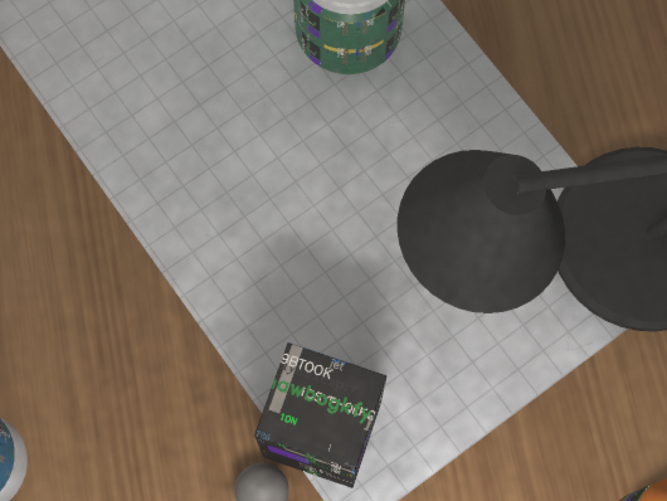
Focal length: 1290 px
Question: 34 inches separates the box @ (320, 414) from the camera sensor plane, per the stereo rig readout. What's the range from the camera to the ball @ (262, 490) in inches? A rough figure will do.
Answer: about 37 inches

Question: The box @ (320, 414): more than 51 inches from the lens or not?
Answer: no

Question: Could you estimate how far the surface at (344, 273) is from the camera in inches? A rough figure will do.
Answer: about 40 inches

